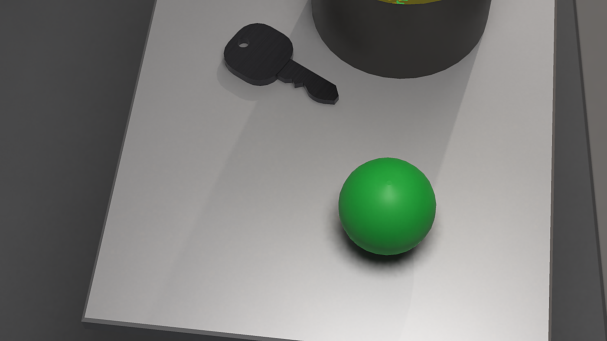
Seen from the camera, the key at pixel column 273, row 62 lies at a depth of 14.7 inches.
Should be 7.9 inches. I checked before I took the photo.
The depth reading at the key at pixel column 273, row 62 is 7.9 inches.
